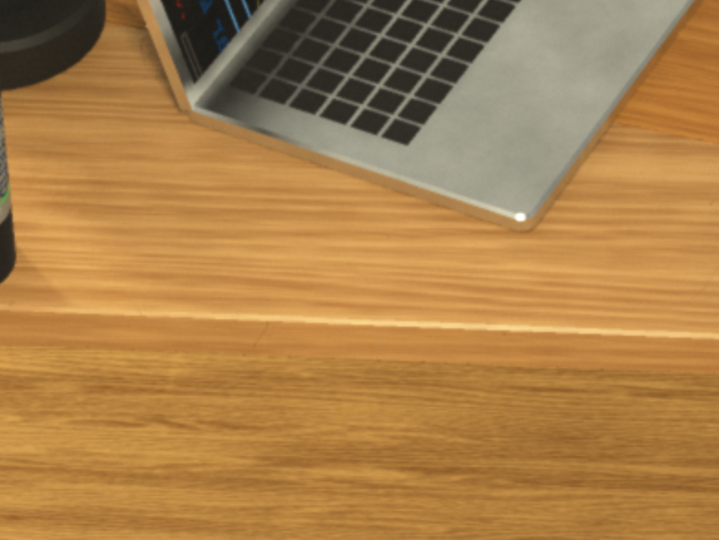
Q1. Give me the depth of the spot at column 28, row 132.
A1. 9.6 feet.

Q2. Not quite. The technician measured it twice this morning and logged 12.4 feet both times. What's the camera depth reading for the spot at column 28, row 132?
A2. 12.4 feet.

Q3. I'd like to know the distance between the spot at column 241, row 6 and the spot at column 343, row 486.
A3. 3.9 feet.

